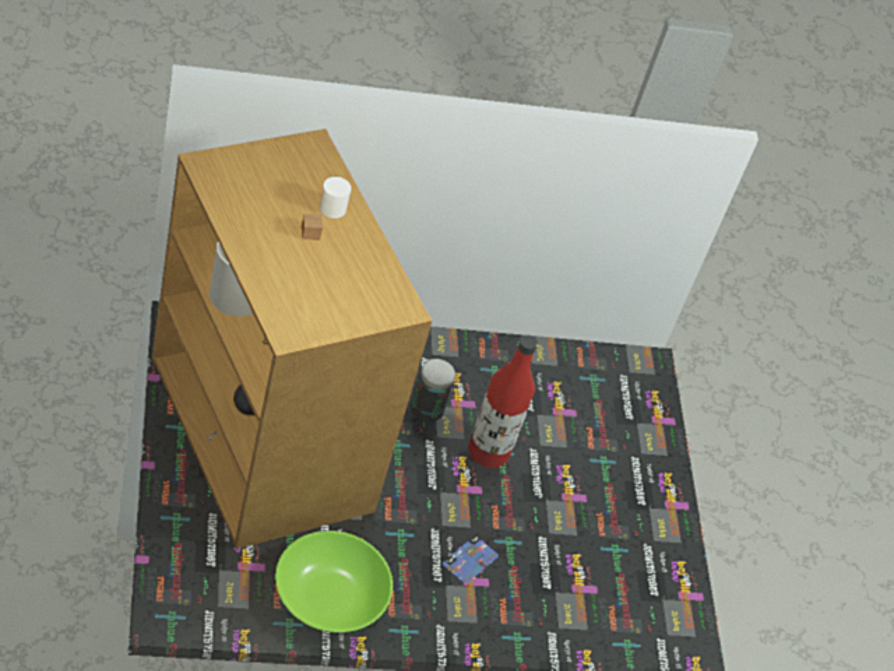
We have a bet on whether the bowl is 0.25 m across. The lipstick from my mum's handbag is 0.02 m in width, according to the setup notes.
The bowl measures 0.18 m across.
